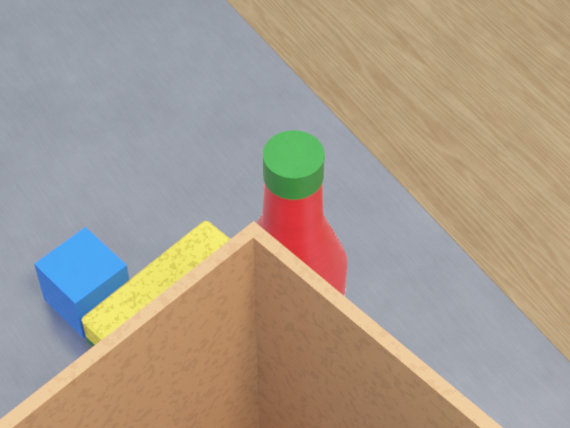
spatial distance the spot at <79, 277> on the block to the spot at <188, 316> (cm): 21.7
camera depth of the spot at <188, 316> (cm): 59.4
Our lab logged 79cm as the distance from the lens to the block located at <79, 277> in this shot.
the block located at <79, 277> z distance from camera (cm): 79
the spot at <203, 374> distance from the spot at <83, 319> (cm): 17.1
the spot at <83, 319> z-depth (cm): 79
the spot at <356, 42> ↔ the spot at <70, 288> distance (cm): 153.6
